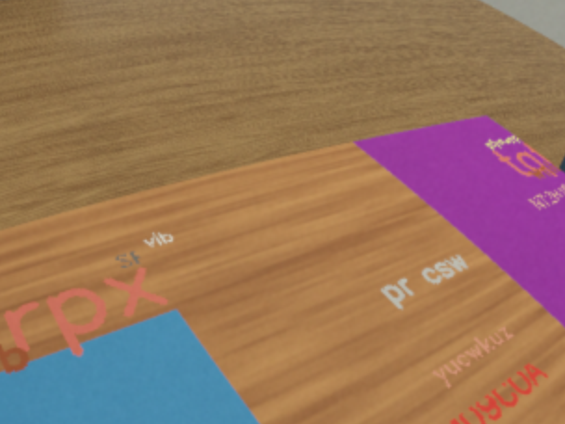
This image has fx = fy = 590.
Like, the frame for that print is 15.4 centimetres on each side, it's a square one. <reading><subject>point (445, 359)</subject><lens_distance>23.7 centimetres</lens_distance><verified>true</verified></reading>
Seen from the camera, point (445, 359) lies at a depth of 23.7 centimetres.
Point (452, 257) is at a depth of 29.4 centimetres.
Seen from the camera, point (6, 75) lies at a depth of 270.5 centimetres.
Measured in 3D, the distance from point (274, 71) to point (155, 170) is 121.3 centimetres.
